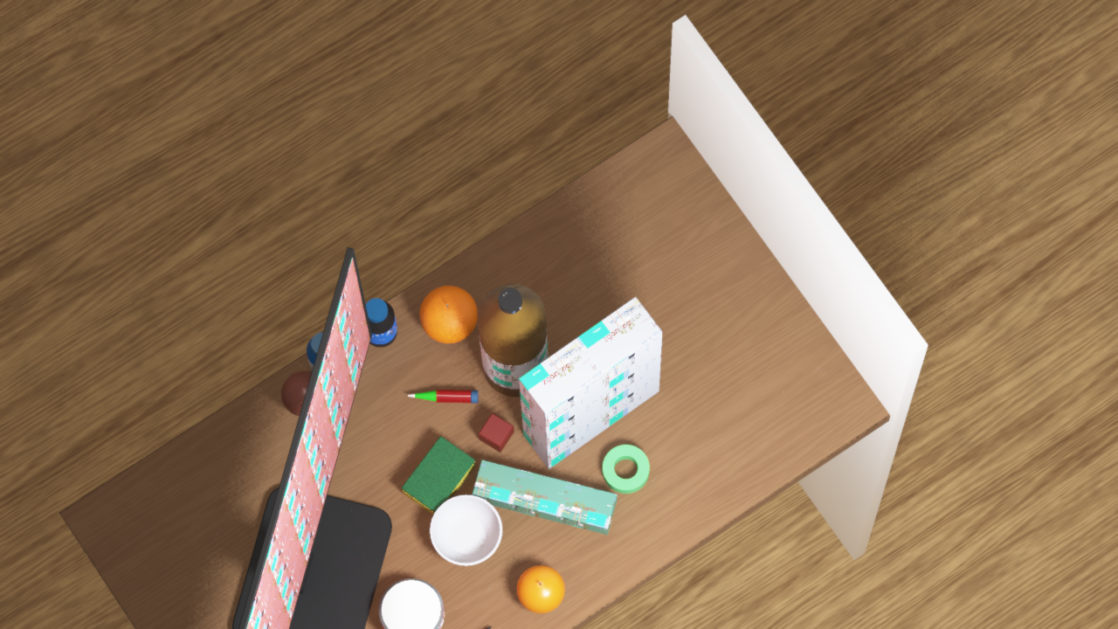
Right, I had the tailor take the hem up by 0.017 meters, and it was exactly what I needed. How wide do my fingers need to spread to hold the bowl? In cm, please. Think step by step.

Distance from the camera ≈ 498.1 cm
Opposite edges: (431, 530), (501, 530)
Span in the image = 501 - 431 = 70 px
Focal length ≈ 3780 px
Real span = distance from the camera × span in the image / focal length = 498.1 × 70 / 3780 = 9.2 cm
